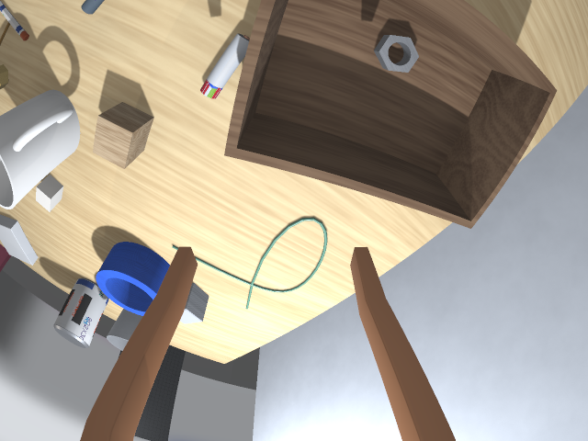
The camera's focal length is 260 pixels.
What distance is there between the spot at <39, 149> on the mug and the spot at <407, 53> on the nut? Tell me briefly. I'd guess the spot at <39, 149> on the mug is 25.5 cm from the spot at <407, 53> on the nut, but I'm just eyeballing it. Roughly 29.6 cm in a straight line.
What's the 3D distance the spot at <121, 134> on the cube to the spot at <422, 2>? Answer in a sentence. My estimate is 21.6 cm.
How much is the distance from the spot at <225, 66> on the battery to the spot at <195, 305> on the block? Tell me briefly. Approximately 28.4 cm.
